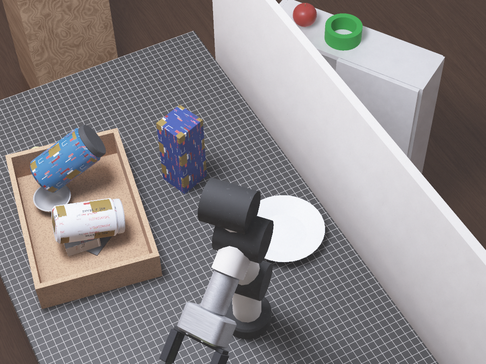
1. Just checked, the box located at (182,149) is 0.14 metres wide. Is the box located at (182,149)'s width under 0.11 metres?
No
